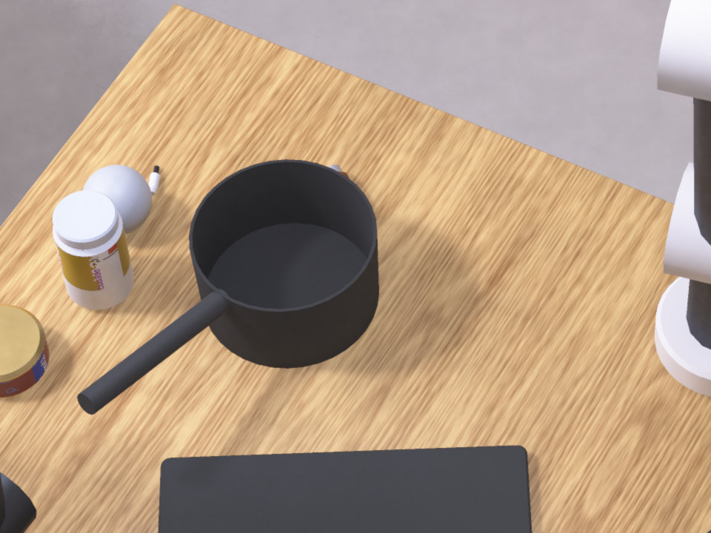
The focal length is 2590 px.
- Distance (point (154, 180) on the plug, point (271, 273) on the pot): 0.16 metres.
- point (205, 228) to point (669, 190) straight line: 1.25 metres.
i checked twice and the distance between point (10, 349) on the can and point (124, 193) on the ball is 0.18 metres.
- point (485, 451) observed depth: 2.22 metres.
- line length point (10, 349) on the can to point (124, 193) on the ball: 0.18 metres.
